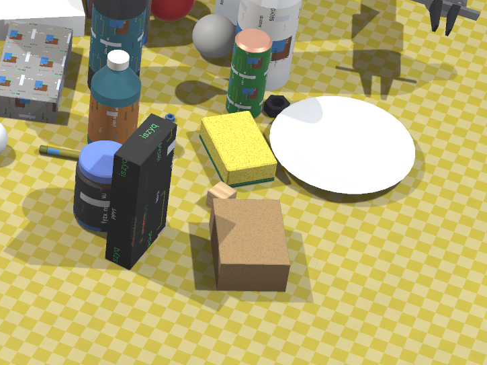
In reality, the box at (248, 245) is 0.1 m wide.
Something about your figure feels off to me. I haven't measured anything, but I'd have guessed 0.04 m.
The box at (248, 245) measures 0.1 m across.
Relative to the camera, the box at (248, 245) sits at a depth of 2.24 m.
